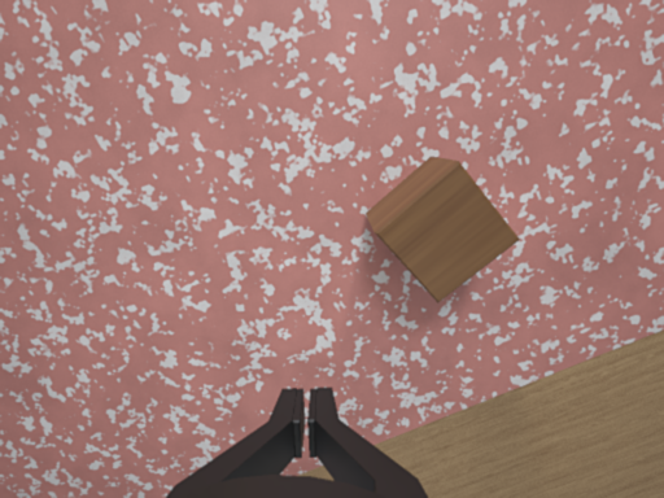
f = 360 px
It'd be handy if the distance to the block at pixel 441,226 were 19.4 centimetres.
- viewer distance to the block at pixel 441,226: 20 centimetres
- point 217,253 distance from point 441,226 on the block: 15.9 centimetres
